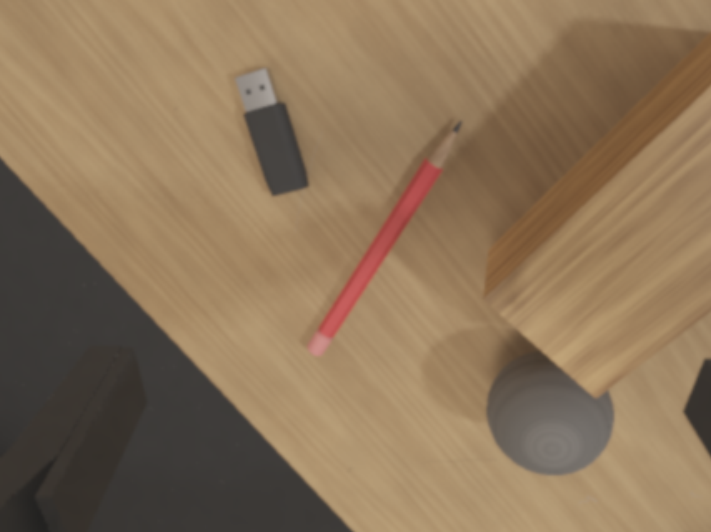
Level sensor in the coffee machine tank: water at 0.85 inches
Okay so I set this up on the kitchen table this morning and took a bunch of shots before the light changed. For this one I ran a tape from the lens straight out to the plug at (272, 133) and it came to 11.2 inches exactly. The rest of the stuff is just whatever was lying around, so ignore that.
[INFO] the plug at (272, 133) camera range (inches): 11.2
